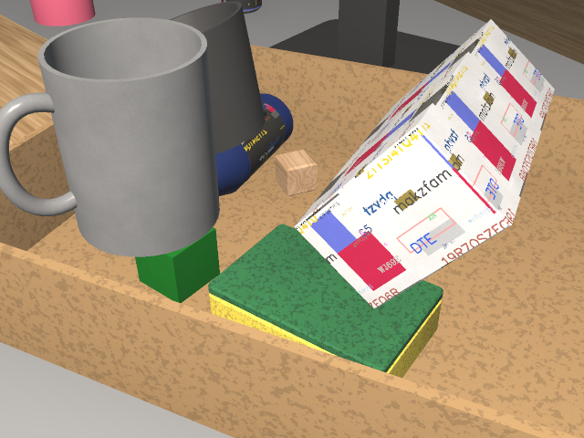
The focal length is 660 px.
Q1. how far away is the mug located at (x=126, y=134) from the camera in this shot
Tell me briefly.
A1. About 0.331m.

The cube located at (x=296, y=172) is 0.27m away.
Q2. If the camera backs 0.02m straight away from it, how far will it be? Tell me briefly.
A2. It works out to 0.29m.

